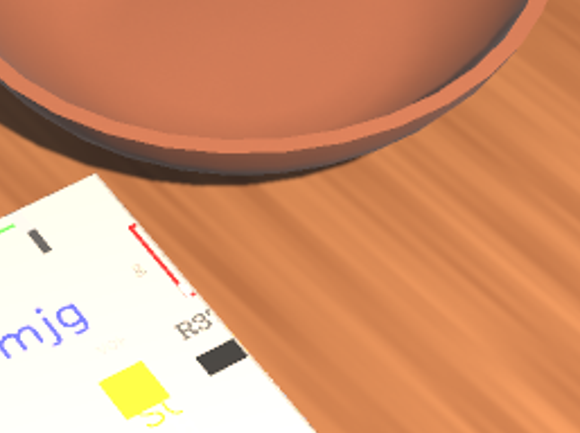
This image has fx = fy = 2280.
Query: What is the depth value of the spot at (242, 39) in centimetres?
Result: 41.2 cm
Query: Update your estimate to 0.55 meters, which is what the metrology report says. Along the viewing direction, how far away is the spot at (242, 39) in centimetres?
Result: 55 cm
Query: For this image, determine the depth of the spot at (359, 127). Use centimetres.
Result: 48.4 cm
